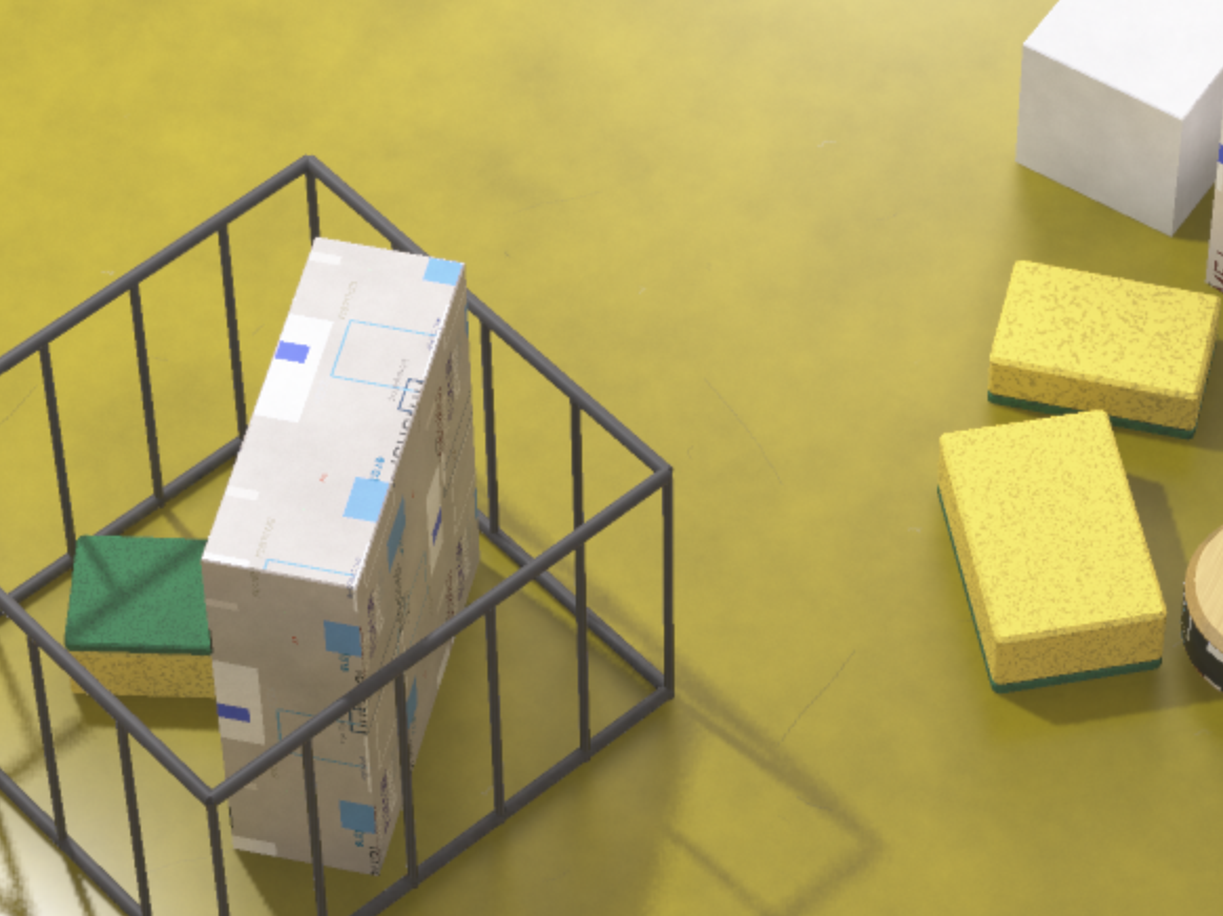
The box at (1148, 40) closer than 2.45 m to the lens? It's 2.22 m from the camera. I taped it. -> yes
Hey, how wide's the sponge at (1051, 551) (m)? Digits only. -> 0.07
